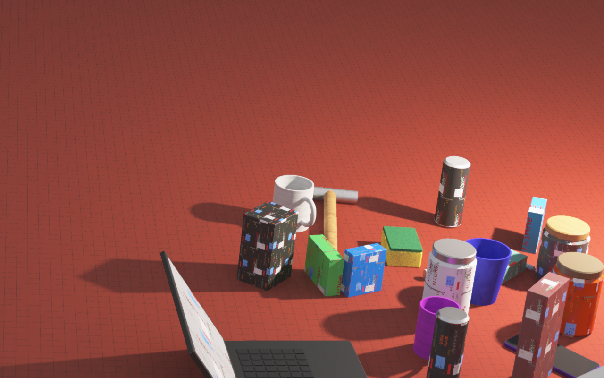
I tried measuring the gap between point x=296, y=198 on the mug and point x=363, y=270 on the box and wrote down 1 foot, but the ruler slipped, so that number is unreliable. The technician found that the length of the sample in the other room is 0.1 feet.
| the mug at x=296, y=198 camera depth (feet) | 11 |
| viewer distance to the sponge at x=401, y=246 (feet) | 10.7 |
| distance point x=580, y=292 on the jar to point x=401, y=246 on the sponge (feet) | 1.2 |
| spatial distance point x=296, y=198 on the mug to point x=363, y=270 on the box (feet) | 0.9 |
